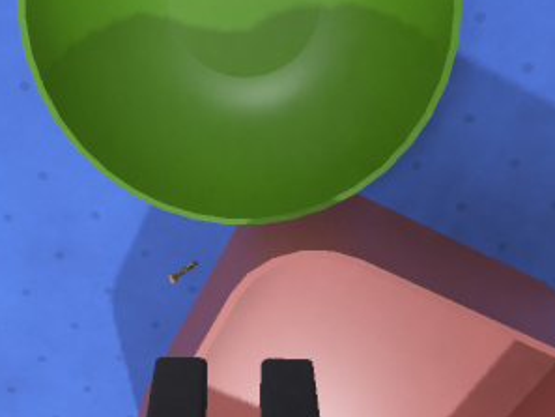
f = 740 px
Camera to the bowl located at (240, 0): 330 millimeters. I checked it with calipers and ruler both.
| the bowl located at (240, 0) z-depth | 330 millimeters. |
